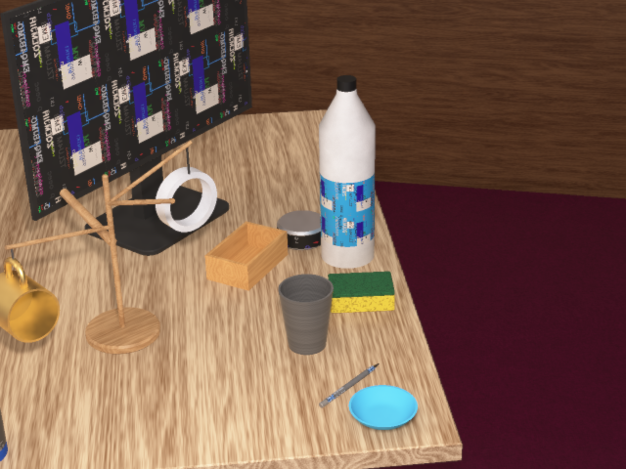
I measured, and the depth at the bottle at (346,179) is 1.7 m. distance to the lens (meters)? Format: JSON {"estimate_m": 1.7}
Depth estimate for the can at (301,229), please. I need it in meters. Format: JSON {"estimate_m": 1.82}
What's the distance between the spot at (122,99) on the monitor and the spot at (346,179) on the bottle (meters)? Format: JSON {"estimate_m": 0.36}
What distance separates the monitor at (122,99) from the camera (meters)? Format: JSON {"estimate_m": 1.77}
